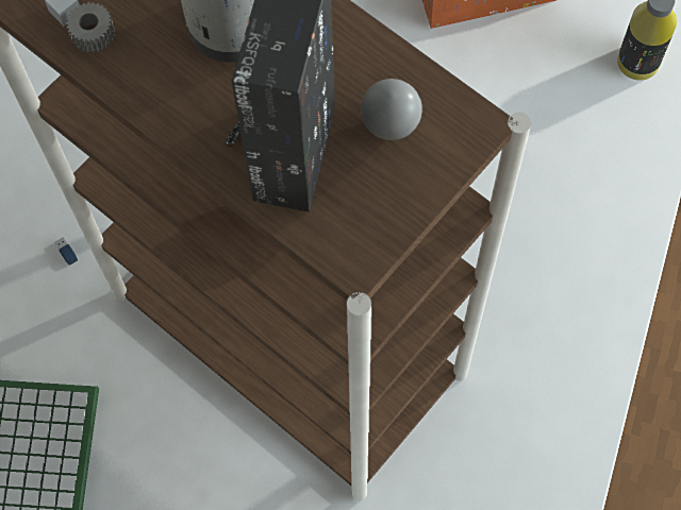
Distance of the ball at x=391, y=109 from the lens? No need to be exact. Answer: ~96 cm.
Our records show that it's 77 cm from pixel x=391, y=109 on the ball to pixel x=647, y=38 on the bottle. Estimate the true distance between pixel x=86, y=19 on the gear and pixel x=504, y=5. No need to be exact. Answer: ~84 cm.
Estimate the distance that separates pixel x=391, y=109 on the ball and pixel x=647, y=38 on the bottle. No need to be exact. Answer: 77 cm.
